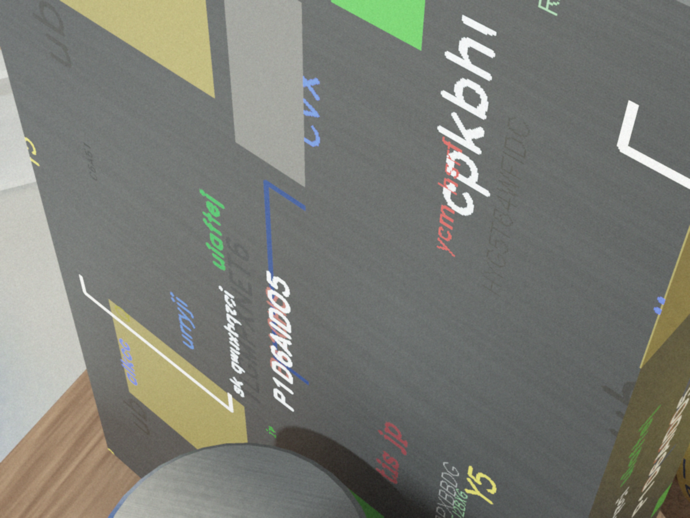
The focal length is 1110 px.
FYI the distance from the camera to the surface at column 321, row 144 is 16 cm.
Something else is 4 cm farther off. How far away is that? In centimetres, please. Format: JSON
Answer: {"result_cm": 20}
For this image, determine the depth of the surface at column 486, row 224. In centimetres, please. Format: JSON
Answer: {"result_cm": 14.4}
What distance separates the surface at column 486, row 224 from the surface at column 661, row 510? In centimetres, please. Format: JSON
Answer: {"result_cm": 19.7}
